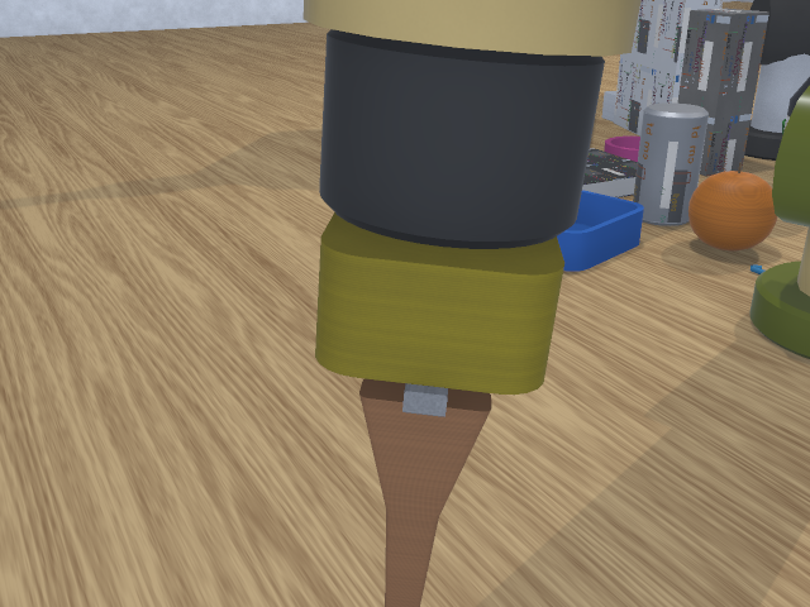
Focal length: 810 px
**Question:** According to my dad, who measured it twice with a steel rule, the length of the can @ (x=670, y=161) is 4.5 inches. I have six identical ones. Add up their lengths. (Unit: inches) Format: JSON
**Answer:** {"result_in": 27}

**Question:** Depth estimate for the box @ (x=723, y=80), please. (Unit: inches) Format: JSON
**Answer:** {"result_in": 35.7}

